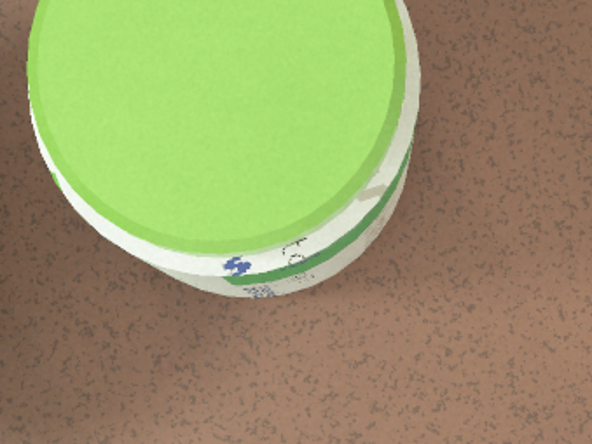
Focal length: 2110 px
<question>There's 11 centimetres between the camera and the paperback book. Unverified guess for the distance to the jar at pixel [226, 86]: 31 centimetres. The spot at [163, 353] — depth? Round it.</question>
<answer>46 centimetres</answer>
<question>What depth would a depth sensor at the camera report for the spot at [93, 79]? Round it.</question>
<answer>35 centimetres</answer>
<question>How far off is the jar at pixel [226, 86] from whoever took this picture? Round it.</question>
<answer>35 centimetres</answer>
